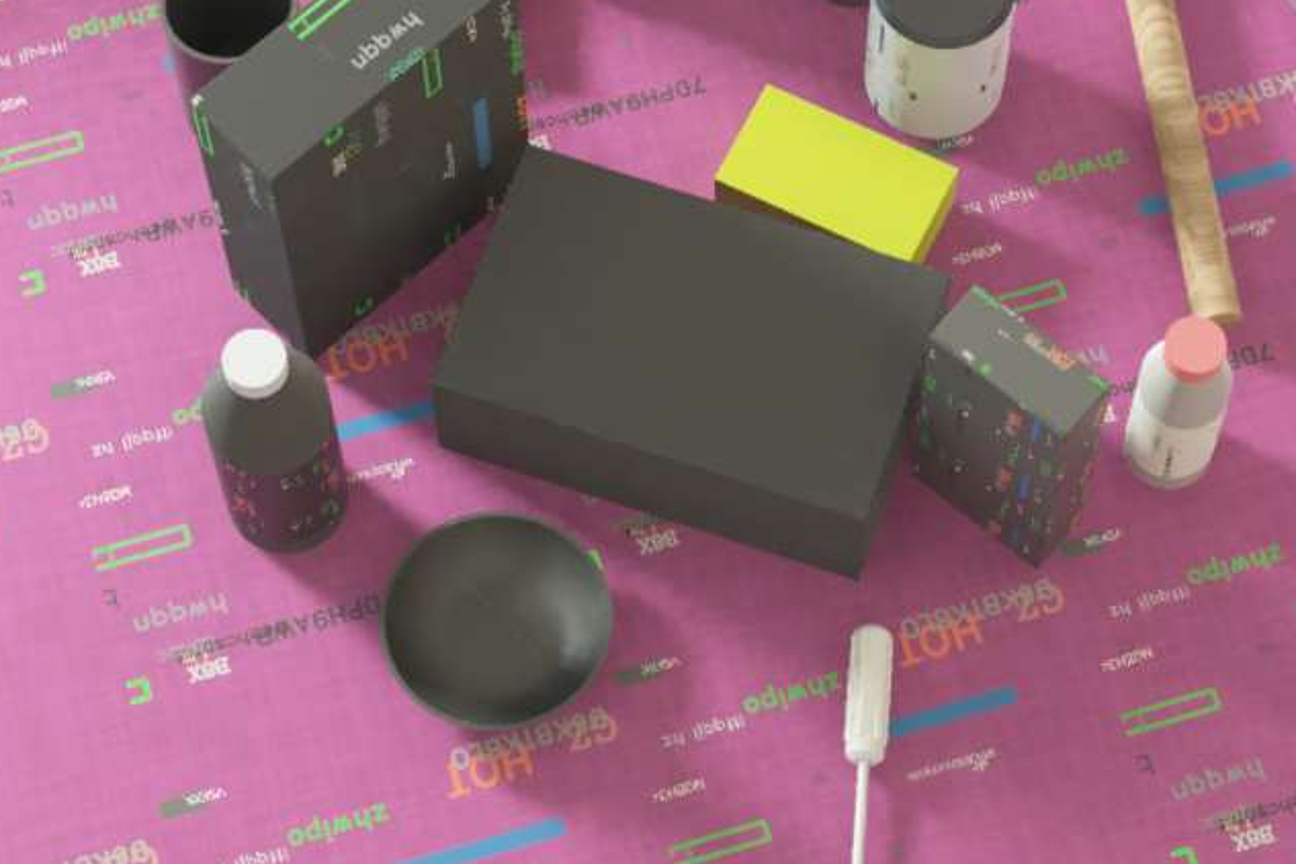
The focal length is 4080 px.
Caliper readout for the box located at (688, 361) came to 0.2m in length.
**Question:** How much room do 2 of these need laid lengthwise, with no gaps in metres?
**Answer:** Going by the figure you gave, it's 0.4m.

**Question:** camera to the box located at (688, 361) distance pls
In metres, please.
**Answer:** The depth is 1.75m.

